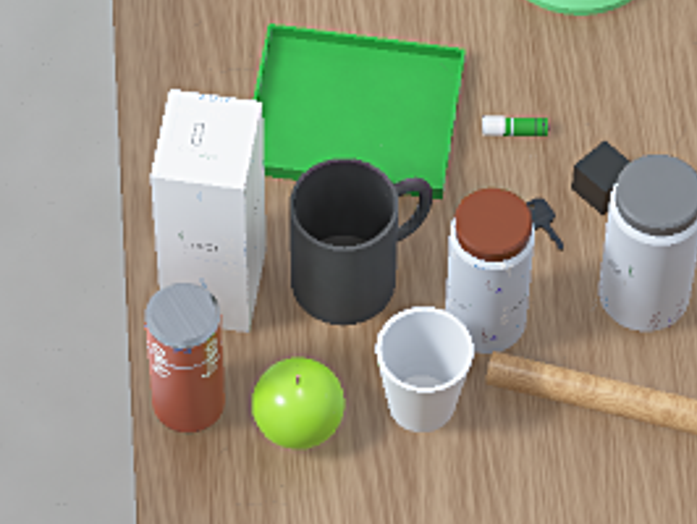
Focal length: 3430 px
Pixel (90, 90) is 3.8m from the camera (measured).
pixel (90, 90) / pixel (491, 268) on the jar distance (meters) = 1.41
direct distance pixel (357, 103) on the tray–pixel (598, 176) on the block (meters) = 0.21
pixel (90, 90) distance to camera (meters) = 3.8
